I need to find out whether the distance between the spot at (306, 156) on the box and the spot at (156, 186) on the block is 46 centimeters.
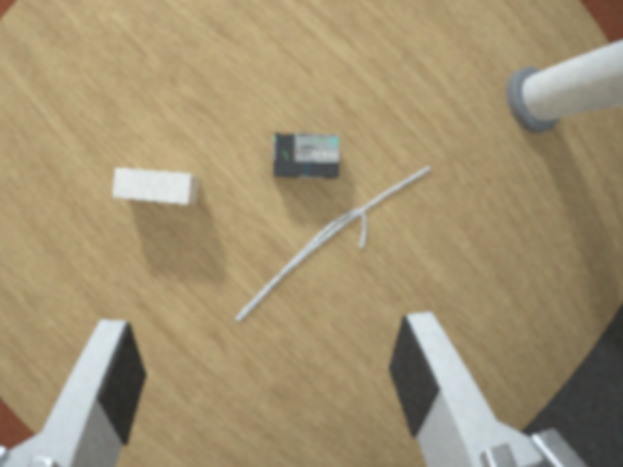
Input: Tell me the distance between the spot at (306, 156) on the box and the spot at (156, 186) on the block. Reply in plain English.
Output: As the crow flies, the spot at (306, 156) on the box to the spot at (156, 186) on the block is 15.3 centimeters.
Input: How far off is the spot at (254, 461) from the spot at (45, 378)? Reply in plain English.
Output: Measured point to point, the spot at (45, 378) and the spot at (254, 461) are 31 centimeters apart.
